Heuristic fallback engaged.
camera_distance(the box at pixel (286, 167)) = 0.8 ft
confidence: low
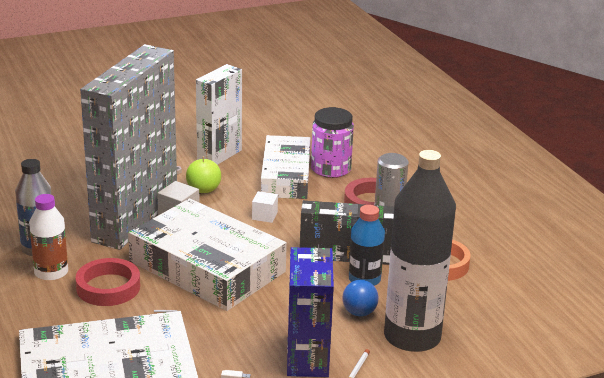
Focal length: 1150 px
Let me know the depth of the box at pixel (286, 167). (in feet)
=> around 7 ft
